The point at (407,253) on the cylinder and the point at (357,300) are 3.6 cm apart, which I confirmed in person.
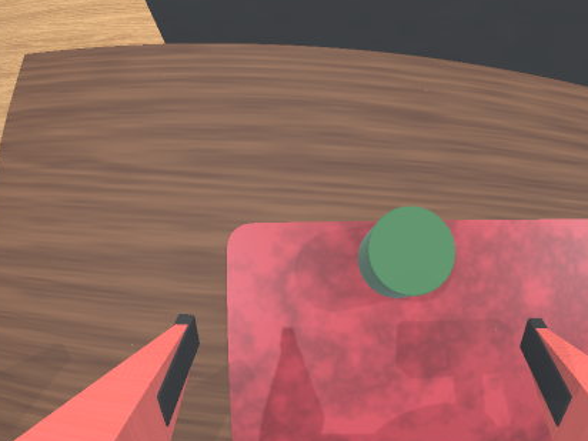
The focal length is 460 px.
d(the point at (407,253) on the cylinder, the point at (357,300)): 3.6 cm
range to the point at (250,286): 18.6 cm
